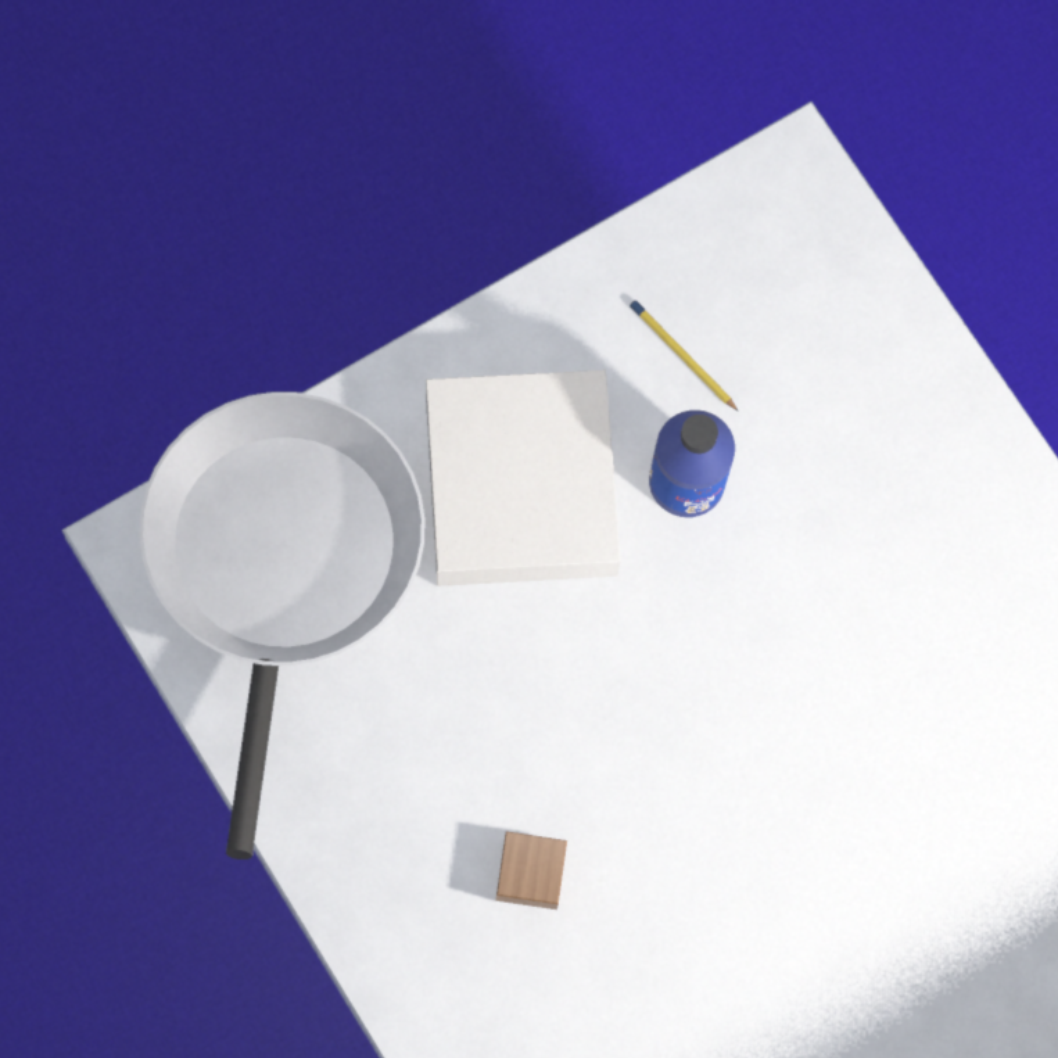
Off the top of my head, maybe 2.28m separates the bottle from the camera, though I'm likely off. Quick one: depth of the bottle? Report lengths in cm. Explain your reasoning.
Physical span ~ 6.4 cm
Edges: (654, 452), (729, 474)
Span in pixels = sqrt((729 - 654)**2 + (474 - 452)**2) = 78 px
Focal length ~ 3390 px
Depth = focal length * physical span / span in pixels = 3390 * 6.4 / 78 = 278.2 cm
